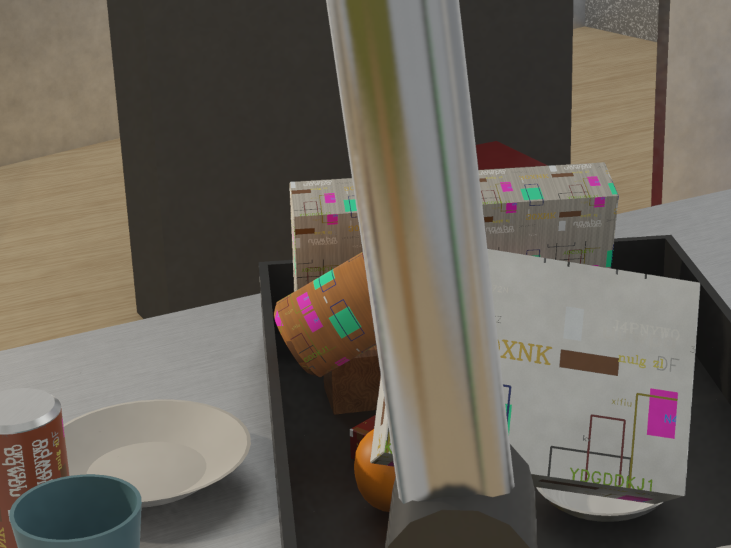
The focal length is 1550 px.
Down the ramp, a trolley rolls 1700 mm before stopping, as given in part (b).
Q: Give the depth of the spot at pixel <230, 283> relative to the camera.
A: 2932 mm
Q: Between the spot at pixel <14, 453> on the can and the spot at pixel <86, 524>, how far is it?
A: 74 mm
